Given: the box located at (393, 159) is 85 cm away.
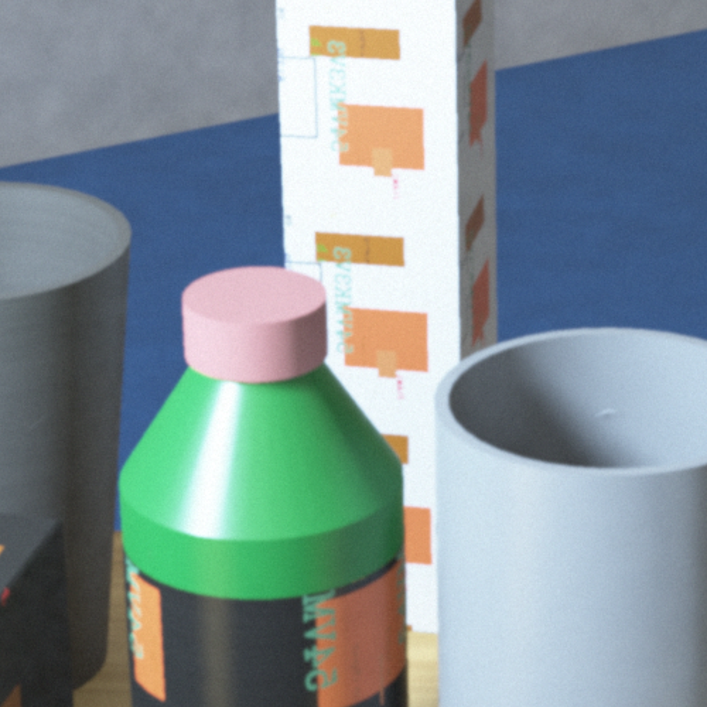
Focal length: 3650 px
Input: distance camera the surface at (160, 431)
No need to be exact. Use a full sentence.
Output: The z-distance from the camera to the surface at (160, 431) is 76 cm.
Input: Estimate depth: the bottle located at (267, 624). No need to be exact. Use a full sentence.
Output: The range from the camera to the bottle located at (267, 624) is 75 cm.
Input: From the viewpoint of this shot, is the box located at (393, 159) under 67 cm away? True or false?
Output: False
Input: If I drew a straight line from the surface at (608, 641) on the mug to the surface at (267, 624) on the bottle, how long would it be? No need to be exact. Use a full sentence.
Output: The direct distance between the surface at (608, 641) on the mug and the surface at (267, 624) on the bottle works out to 7 cm.
